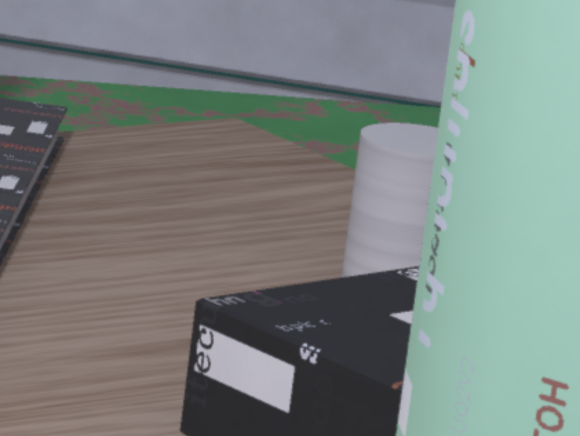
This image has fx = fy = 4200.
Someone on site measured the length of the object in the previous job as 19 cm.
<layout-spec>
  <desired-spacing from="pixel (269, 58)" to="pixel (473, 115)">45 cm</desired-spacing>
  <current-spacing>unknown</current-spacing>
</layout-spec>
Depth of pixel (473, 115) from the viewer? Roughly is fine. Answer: Depth: 66 cm.
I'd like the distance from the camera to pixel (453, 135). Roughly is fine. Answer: I'd say 67 cm.
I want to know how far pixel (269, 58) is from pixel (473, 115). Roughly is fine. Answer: About 176 cm apart.
